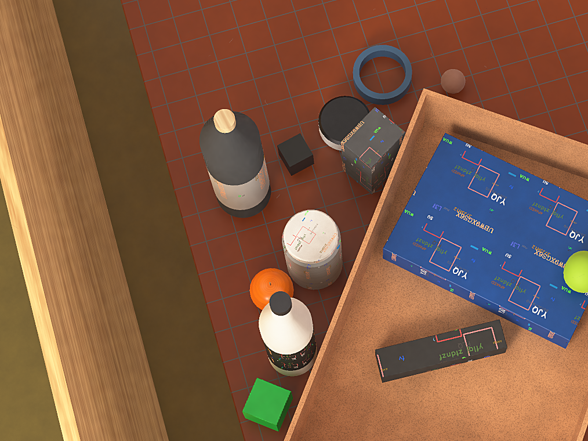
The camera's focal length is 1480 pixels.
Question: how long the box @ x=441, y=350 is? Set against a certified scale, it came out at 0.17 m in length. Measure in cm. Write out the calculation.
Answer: Actual size ≈ 17.0 cm (given)
No estimate is needed, so the answer is 17.0 cm.
